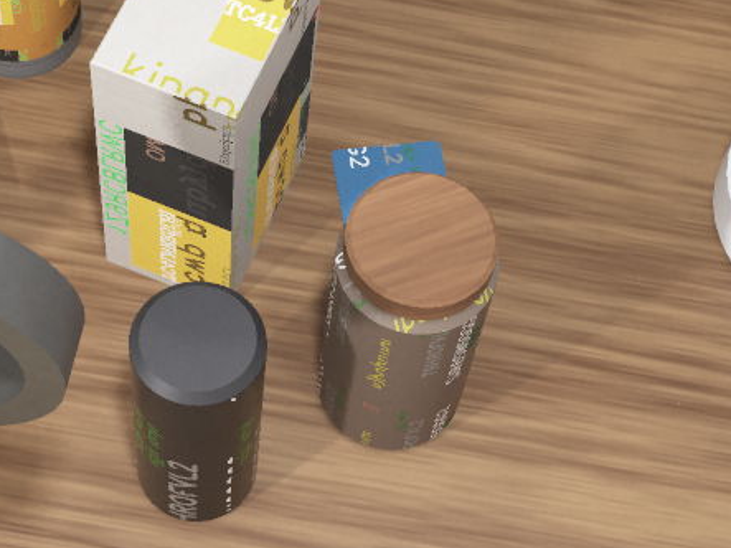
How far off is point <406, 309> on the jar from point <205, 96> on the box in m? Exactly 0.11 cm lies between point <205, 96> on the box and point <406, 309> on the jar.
That 0.11 cm doesn't fit this picture. I'd estimate 0.114 metres.
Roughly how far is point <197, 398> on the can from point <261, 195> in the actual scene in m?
~0.161 metres
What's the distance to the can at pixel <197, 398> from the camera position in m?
~0.708 metres
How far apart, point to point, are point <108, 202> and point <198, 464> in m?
~0.136 metres
